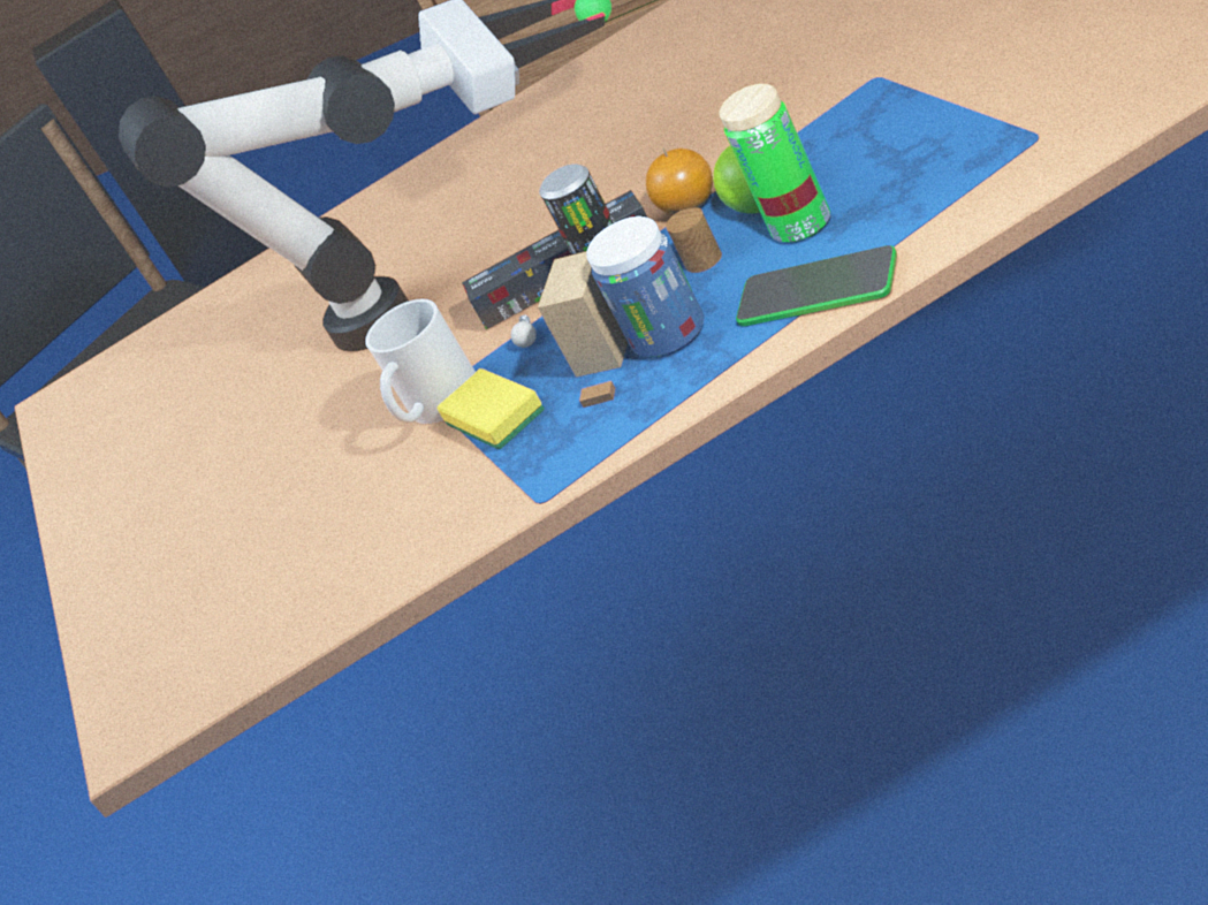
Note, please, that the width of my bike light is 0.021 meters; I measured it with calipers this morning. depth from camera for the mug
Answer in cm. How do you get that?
Actual span ~ 8.9 cm
Opposite edges: (381, 386), (456, 341)
Span in the image = sqrt((456 - 381)**2 + (386 - 341)**2) = 87 px
Focal length ~ 1840 px
Distance from the camera = focal length * actual span / span in the image = 1840 * 8.9 / 87 = 188.2 cm
